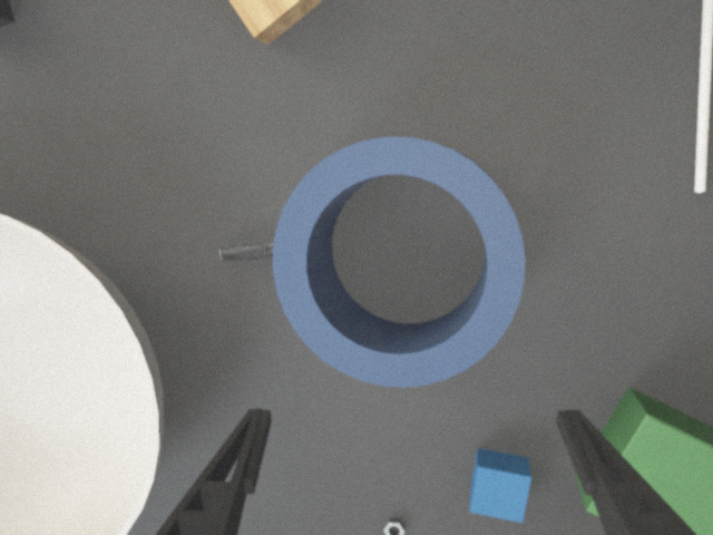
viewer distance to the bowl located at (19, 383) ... 34.7 centimeters
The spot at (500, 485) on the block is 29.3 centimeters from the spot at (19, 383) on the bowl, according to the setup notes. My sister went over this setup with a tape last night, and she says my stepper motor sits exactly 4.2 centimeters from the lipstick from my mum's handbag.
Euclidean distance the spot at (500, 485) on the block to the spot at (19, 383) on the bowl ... 29.3 centimeters
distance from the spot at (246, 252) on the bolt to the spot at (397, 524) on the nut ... 17.7 centimeters
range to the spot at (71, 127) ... 34 centimeters
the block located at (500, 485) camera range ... 30.8 centimeters
